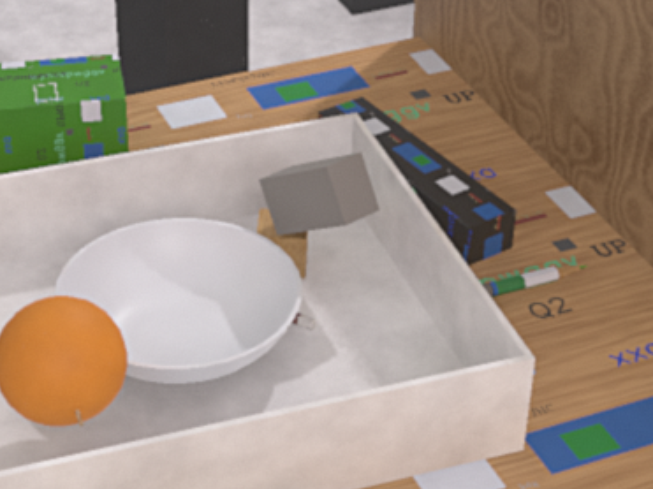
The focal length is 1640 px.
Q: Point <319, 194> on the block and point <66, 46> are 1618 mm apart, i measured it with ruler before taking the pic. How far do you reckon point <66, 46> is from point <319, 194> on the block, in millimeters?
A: 1618 mm
